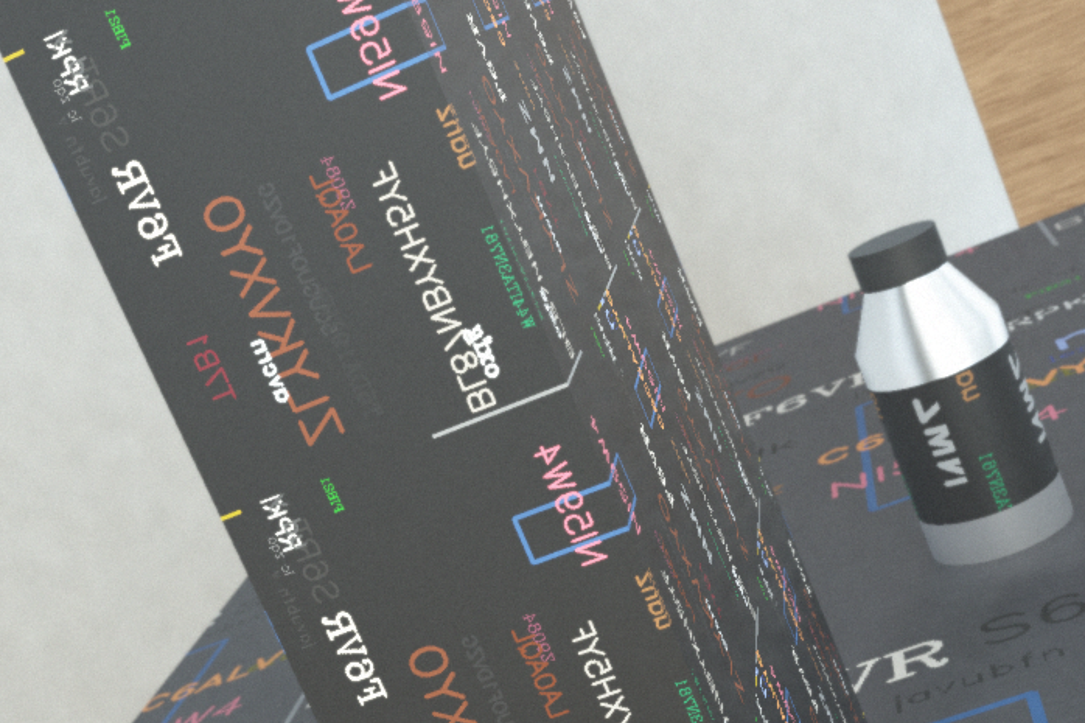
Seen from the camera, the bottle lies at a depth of 630 mm.
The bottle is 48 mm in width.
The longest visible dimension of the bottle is 114 mm.
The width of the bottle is 48 mm.
